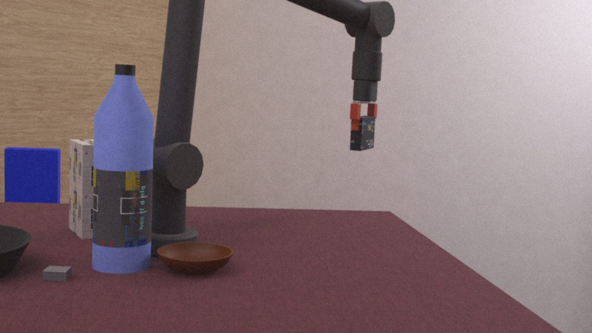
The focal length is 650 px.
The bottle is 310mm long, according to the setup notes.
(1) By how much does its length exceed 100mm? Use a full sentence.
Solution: That would be 210mm.
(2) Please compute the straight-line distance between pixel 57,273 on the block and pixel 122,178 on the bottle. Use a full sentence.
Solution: A string stretched from pixel 57,273 on the block to pixel 122,178 on the bottle would measure 161mm.
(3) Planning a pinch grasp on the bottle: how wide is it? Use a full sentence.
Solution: Edge to edge, the bottle spans 85mm.
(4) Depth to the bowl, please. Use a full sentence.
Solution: The distance between the lens and the bowl is 1048mm.
